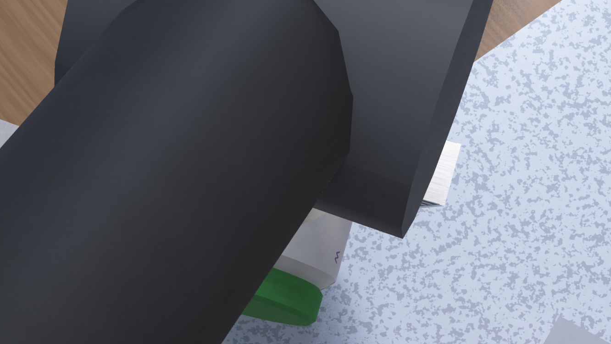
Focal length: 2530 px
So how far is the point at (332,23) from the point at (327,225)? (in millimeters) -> 324
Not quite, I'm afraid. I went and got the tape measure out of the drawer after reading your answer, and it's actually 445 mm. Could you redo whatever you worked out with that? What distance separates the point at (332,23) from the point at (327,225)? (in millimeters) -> 445
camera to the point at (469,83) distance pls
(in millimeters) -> 1598
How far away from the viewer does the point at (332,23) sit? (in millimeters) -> 972
